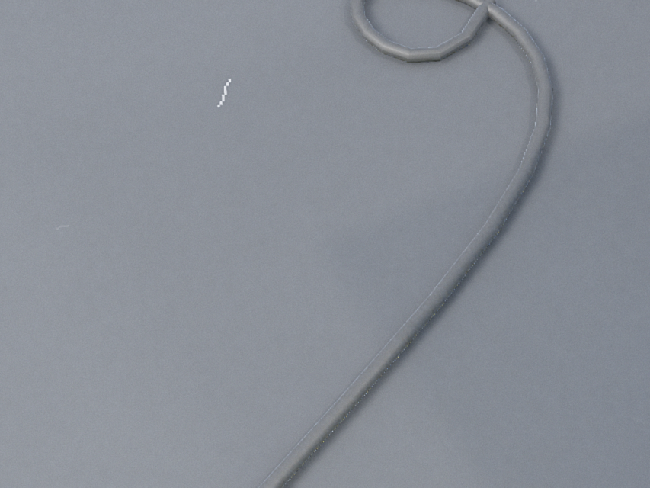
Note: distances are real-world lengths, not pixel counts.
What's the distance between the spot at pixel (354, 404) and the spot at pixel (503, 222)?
7.6 centimeters

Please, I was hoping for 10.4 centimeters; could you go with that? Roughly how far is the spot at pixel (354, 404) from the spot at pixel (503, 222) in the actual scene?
7.6 centimeters

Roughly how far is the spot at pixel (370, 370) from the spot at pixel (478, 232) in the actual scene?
5.8 centimeters

